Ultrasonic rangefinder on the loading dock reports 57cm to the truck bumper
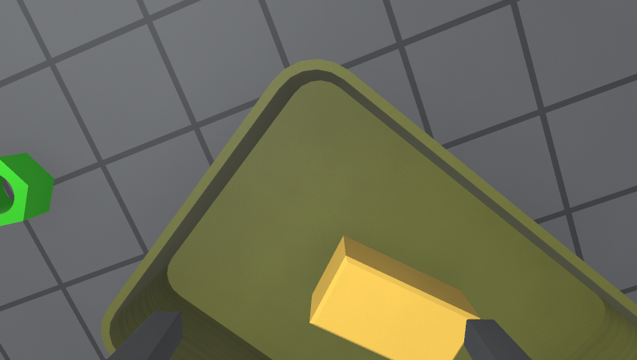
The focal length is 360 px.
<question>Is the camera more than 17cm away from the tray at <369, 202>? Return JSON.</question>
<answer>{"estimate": false}</answer>
